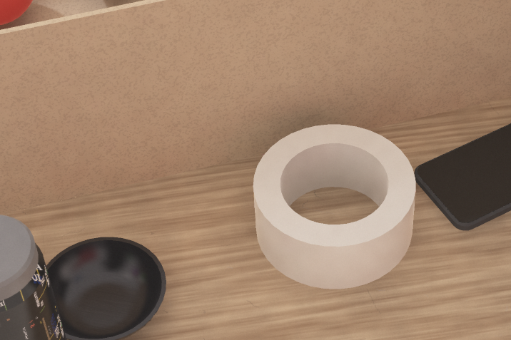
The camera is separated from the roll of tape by 83.2 cm.
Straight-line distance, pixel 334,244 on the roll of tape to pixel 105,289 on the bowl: 16.5 cm.
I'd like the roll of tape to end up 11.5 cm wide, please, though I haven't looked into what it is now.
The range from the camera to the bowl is 86.7 cm.
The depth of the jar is 70.9 cm.
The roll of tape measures 11 cm across.
